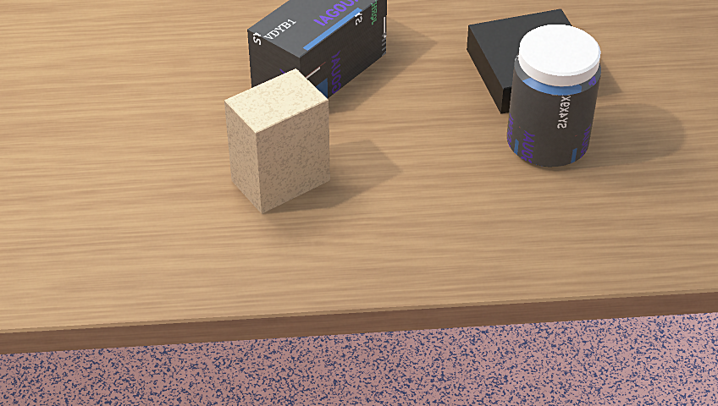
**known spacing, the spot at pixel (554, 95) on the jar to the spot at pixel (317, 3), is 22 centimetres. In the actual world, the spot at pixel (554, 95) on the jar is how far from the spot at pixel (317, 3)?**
22 centimetres.

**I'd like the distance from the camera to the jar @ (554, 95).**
99.4 centimetres.

